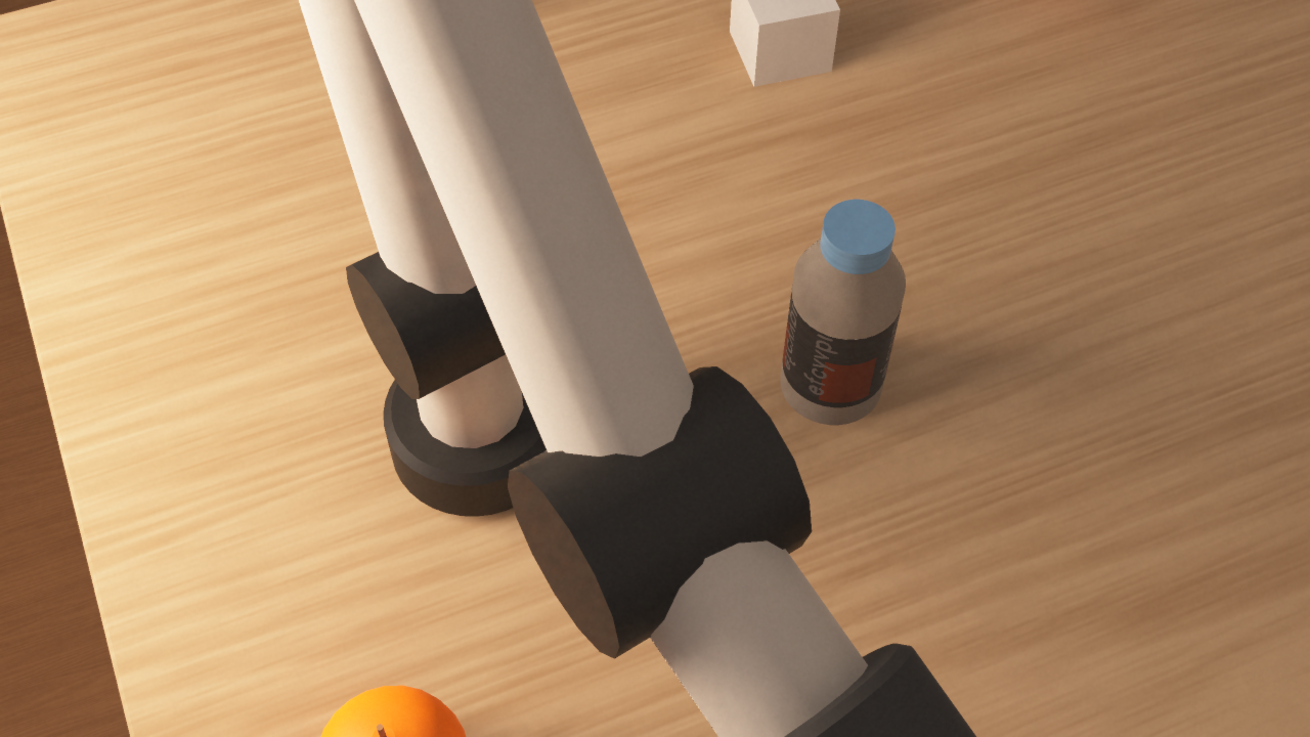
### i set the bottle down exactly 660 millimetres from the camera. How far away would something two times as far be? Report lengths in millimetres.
1320 millimetres

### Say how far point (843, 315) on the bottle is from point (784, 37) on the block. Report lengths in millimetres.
225 millimetres

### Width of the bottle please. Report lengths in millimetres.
46 millimetres

